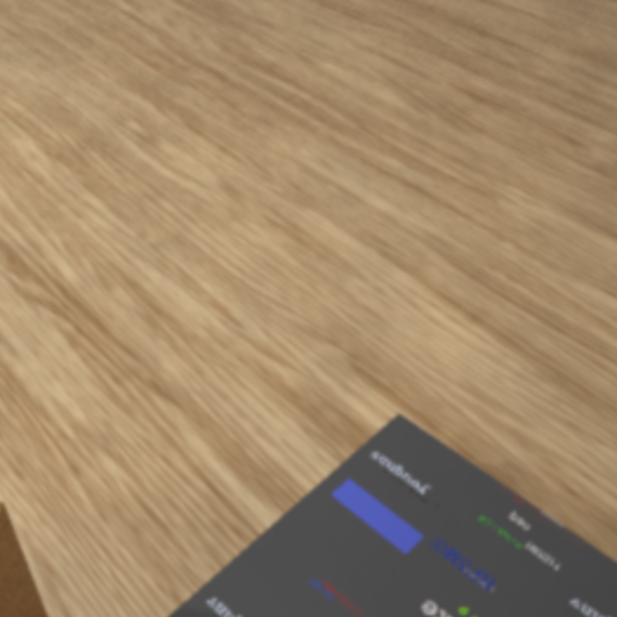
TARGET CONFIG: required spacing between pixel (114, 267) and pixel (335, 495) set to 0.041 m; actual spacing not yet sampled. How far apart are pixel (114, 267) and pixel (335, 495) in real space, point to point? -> Roughly 0.19 m.
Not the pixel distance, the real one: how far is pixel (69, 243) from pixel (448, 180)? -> I'd say 0.226 m.
